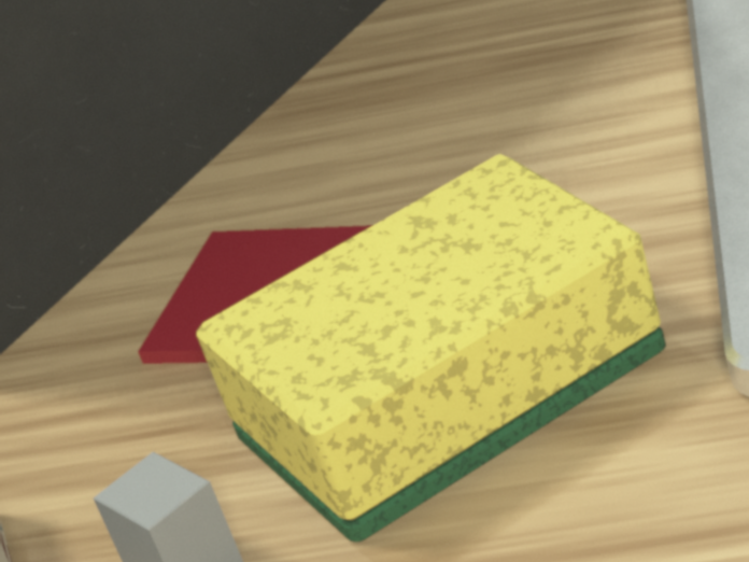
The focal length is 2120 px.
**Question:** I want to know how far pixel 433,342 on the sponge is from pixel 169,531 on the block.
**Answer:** 0.071 m

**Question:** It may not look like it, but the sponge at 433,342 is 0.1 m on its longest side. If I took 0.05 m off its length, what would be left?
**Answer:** 0.05 m

